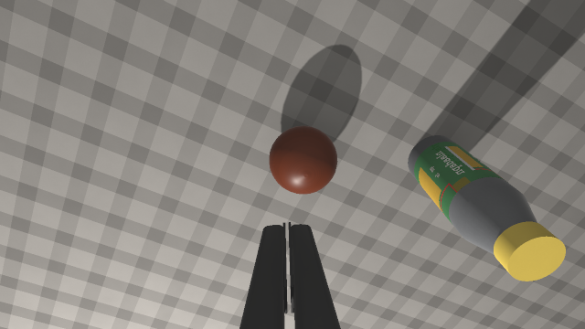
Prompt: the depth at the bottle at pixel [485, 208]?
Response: about 0.198 m

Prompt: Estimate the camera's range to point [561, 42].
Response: about 0.256 m

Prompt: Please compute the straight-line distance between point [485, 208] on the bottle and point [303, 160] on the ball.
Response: about 0.115 m

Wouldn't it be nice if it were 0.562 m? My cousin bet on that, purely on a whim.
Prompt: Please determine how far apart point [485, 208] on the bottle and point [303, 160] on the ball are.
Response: about 0.115 m

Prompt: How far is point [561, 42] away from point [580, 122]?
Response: about 0.076 m

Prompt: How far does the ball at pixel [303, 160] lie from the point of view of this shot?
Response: about 0.233 m

